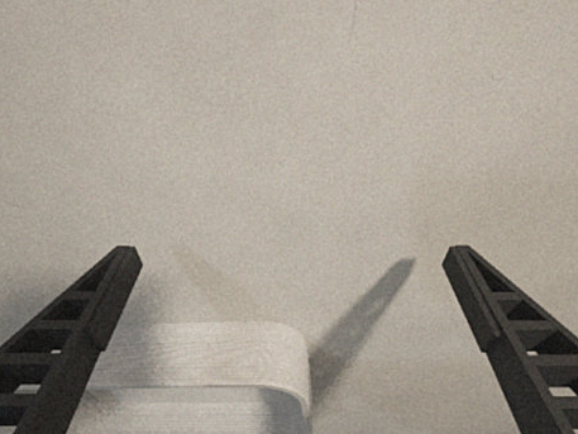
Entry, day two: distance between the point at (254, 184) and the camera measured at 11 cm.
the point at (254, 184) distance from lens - 11 cm
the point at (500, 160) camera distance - 10 cm
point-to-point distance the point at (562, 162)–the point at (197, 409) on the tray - 24 cm
